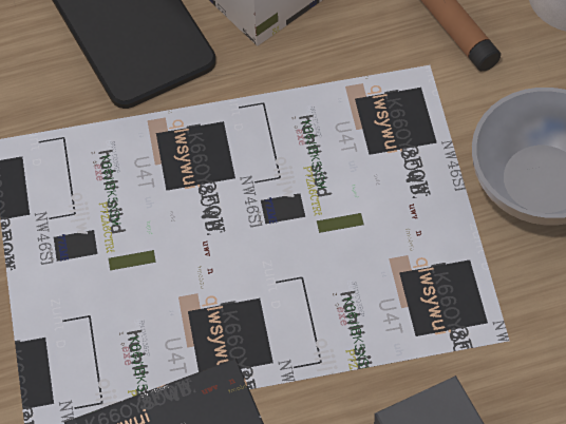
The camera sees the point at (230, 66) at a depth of 42.9 in.
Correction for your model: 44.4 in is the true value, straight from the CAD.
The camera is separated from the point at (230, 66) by 44.4 in.
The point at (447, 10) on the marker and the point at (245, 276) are 9.6 in apart.
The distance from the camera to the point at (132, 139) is 43.3 in.
